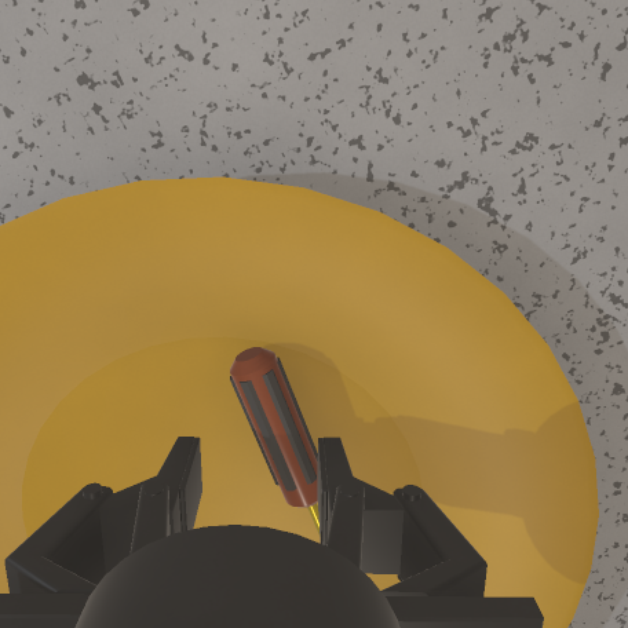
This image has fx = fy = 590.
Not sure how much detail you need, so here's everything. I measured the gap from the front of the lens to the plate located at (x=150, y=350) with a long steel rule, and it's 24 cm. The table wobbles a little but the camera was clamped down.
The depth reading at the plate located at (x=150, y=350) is 24 cm.
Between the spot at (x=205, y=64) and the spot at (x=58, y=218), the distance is 8 cm.
